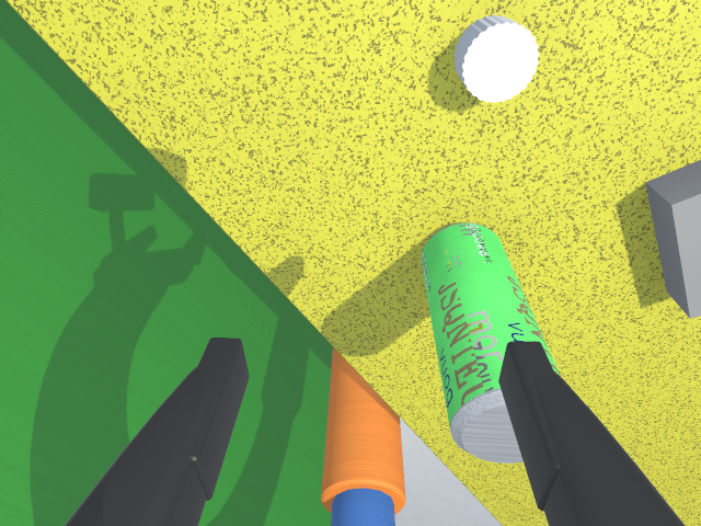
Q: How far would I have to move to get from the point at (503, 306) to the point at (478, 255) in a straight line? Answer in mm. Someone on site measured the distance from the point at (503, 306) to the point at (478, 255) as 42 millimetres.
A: 42 millimetres
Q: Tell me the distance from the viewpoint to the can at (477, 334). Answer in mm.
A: 201 millimetres
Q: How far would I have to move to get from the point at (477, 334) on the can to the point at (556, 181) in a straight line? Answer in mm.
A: 120 millimetres
